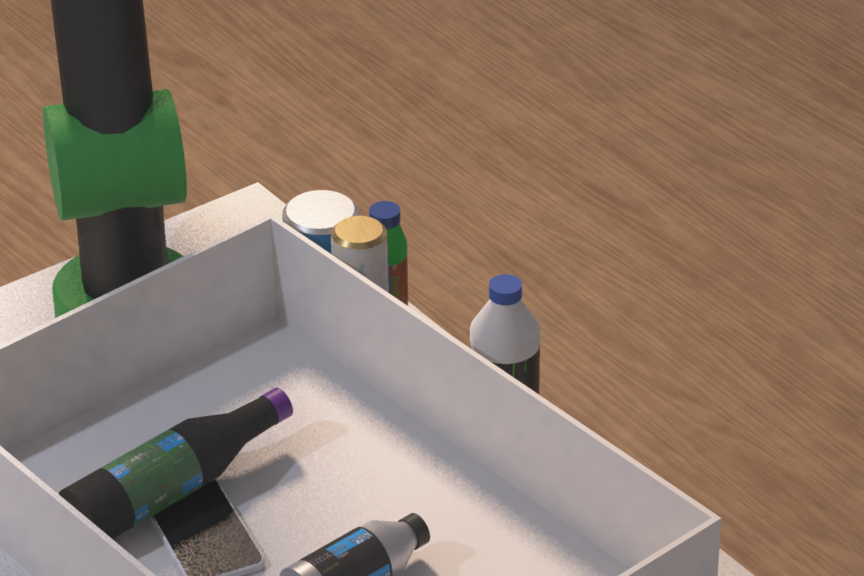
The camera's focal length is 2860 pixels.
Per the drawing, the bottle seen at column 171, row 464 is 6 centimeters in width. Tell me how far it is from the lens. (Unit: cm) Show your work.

Actual span = 6.0 cm (from the question)
Opposite edges: (165, 431), (198, 489)
Apparent span = √((198 - 165)² + (489 - 431)²) = 67 px
Distance from the camera = focal length · actual span / apparent span = 2860 · 6.0 / 67 = 256.1 cm
